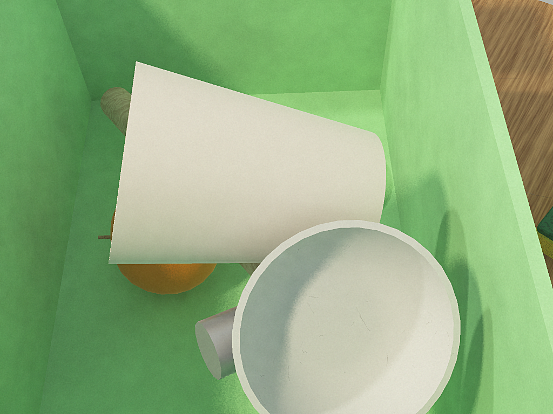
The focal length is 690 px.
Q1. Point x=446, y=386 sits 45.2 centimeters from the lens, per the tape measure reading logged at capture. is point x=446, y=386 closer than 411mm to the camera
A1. Nope.

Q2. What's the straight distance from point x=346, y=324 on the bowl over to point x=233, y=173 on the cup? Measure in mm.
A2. About 99mm.

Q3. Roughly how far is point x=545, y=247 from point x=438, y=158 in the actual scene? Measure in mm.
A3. About 189mm.

